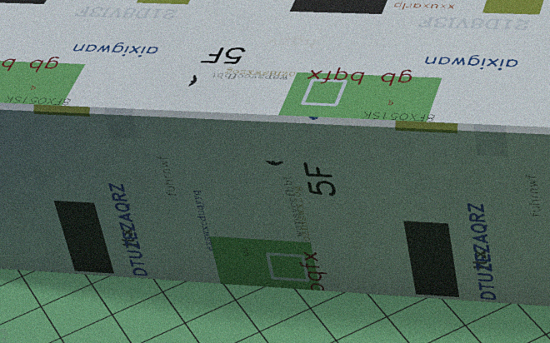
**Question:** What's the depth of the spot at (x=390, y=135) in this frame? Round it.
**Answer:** 33cm

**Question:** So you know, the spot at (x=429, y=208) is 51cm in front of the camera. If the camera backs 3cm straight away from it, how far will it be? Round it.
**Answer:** 54cm

